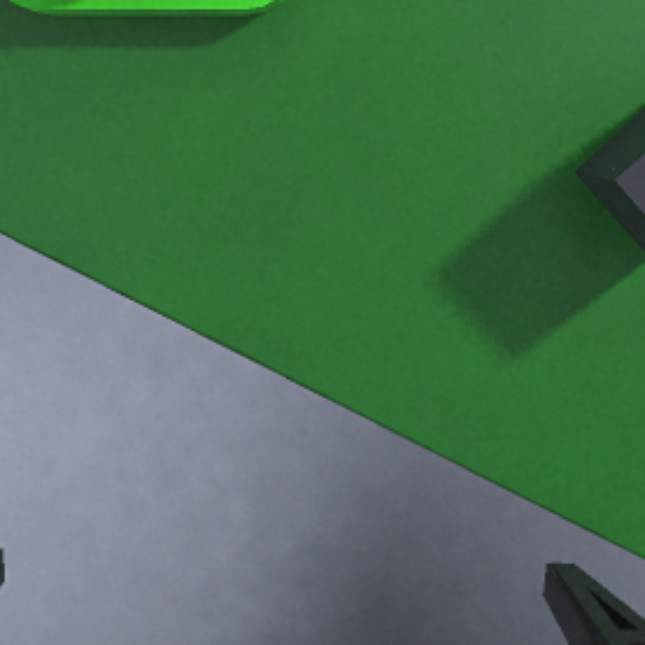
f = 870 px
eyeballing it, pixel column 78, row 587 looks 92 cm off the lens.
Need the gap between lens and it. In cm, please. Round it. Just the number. 129
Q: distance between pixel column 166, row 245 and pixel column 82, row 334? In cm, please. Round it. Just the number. 92
